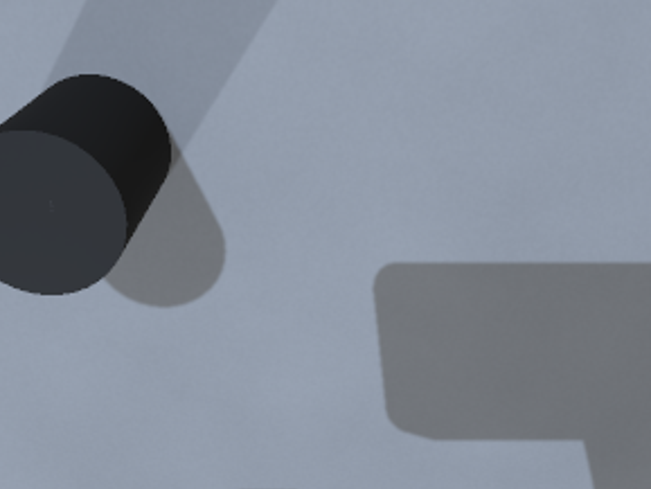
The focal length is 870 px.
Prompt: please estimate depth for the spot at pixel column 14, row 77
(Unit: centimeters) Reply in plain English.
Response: Approximately 13.4cm.

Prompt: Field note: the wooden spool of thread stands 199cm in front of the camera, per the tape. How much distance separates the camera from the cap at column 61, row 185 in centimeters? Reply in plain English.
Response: The depth is 10.9cm.

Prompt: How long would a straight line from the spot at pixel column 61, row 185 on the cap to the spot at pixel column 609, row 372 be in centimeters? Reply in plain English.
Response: Close to 9.7cm.

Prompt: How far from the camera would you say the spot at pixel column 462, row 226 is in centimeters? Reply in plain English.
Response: 14.1cm.

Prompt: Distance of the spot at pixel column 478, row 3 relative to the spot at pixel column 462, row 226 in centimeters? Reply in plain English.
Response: Estimated: 3.5cm.

